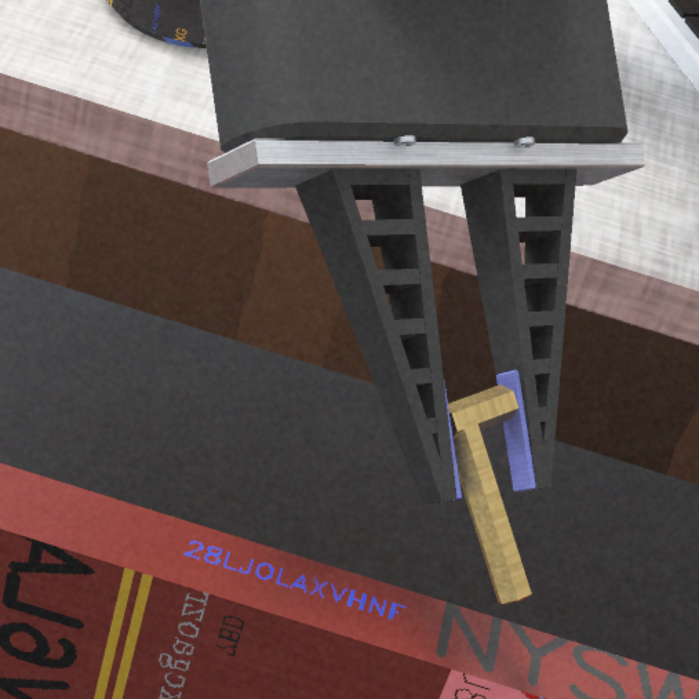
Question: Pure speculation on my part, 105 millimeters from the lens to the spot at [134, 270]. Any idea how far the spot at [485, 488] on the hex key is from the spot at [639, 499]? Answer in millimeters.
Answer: 1298

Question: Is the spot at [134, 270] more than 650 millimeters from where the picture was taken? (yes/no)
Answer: yes

